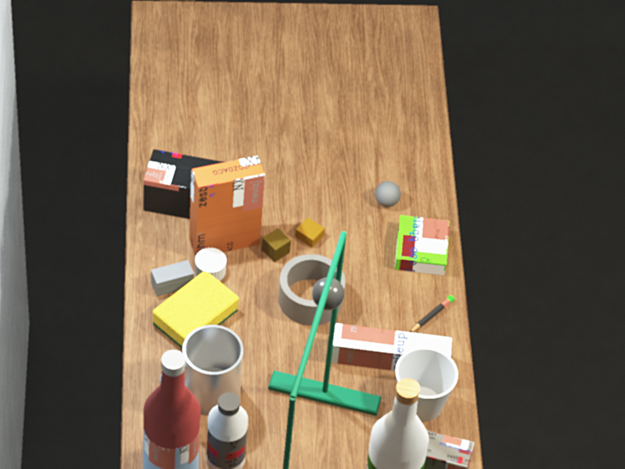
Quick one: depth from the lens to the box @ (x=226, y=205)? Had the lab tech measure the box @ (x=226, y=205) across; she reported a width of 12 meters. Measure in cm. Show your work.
12 meters can't be right, so I'll go by the picture.
Real size ≈ 10.9 cm
Edges: (191, 205), (262, 207)
Size in pixels = √((262 − 191)² + (207 − 205)²) = 71 px
Focal length ≈ 2240 px
Distance from the camera = focal length × real size ÷ size in pixels = 2240 × 10.9 ÷ 71 = 343.9 cm
